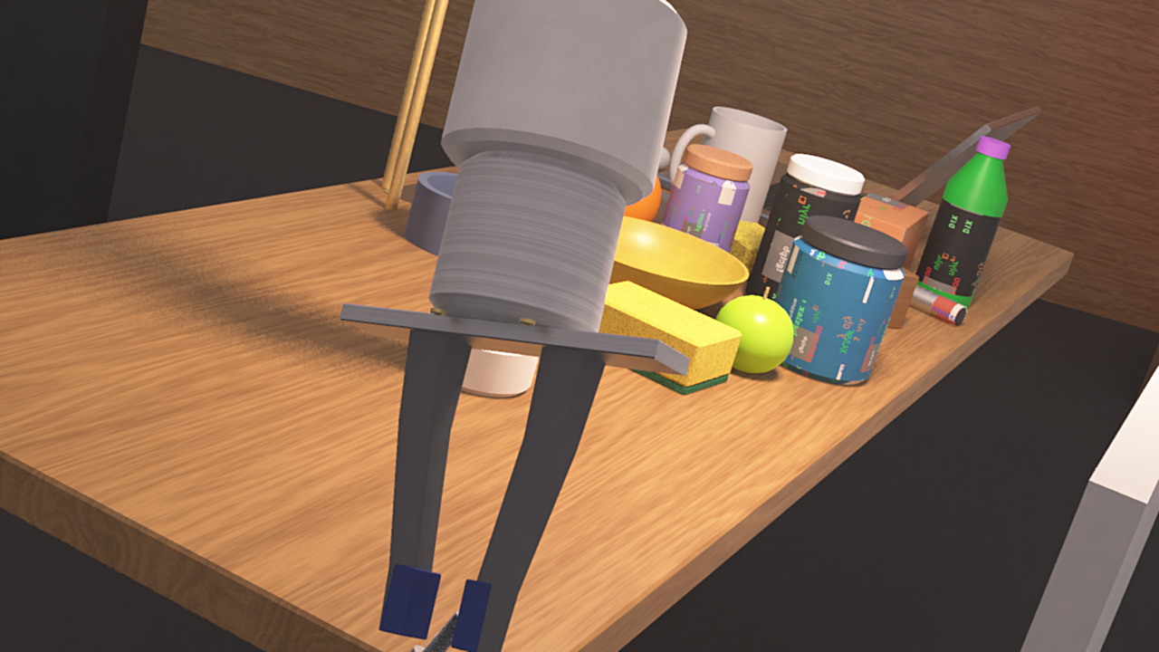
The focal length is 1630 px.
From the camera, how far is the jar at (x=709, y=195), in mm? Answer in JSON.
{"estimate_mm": 1420}

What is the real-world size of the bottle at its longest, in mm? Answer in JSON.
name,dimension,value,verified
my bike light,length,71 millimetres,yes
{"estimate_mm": 157}

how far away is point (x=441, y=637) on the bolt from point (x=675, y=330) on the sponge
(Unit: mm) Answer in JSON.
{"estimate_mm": 645}

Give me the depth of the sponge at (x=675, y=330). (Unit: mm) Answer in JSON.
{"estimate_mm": 1139}

